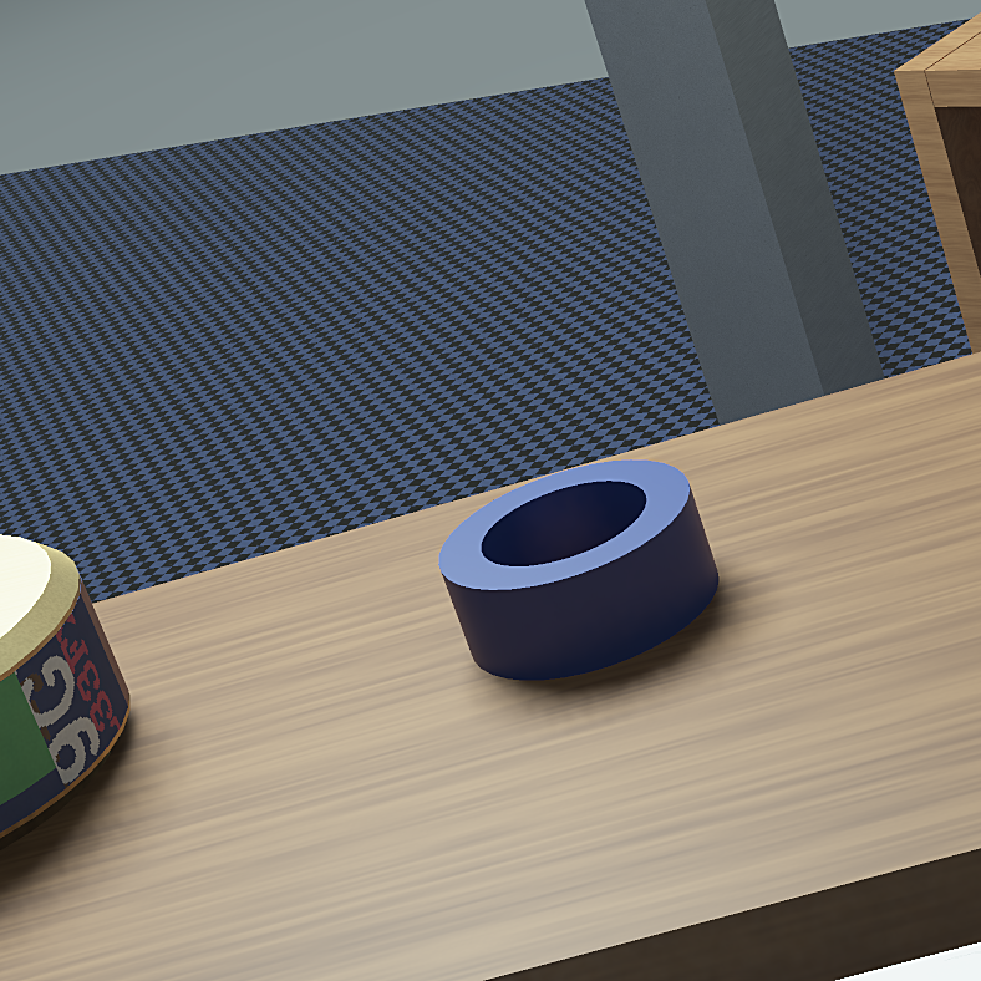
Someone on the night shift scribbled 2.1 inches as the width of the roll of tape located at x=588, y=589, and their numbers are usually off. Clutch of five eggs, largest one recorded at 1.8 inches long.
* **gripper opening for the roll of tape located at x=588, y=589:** 1.9 inches
